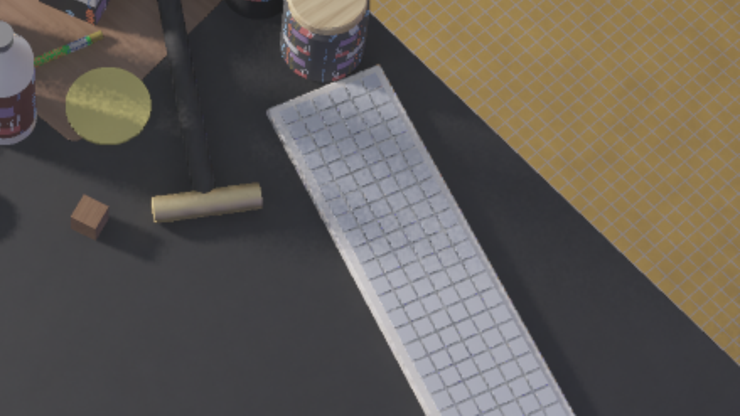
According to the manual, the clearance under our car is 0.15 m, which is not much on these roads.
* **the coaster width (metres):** 0.1
